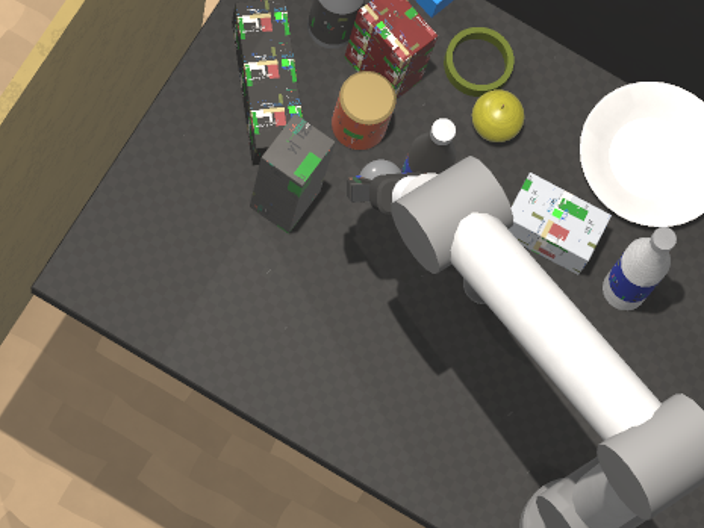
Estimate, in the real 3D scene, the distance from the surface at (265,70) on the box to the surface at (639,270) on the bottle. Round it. around 0.6 m
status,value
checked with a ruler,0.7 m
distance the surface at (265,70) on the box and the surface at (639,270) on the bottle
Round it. 0.7 m
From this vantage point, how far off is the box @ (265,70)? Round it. around 4.1 m
